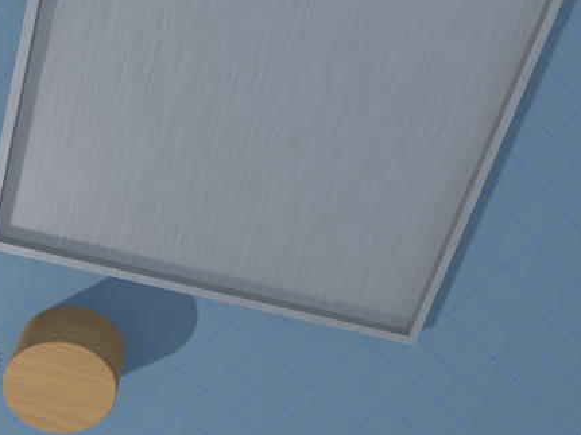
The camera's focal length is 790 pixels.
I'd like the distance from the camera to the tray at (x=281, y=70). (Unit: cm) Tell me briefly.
The depth of the tray at (x=281, y=70) is 38.2 centimeters.

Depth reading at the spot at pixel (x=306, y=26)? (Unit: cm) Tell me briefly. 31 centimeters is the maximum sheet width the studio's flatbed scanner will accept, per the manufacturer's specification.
The distance between the lens and the spot at pixel (x=306, y=26) is 37.3 centimeters.

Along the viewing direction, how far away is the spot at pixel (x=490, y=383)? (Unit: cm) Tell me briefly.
The range from the camera to the spot at pixel (x=490, y=383) is 47.5 centimeters.

